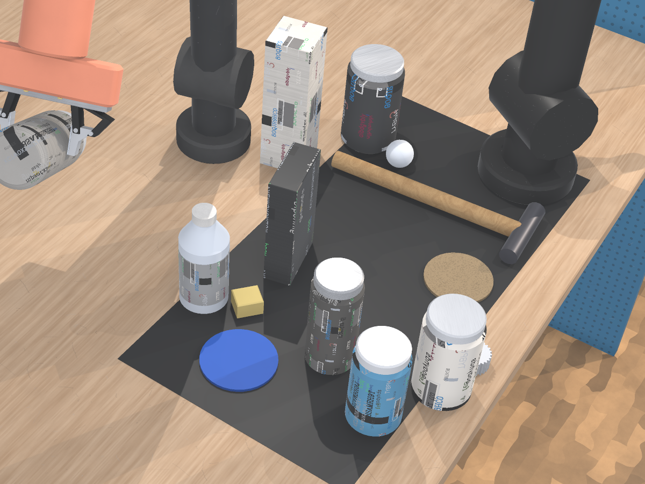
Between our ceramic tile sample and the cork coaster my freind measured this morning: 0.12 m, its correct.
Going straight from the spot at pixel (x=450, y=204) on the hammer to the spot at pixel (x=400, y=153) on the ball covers 0.1 m.
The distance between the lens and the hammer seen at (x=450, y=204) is 1.7 m.
